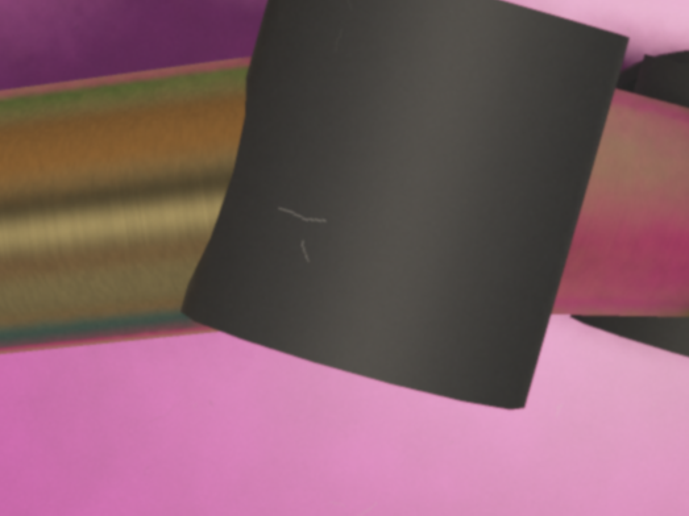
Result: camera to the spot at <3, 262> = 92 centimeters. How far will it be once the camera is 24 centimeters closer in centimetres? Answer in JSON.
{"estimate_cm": 68}
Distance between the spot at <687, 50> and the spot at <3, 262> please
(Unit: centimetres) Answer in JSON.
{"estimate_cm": 51.2}
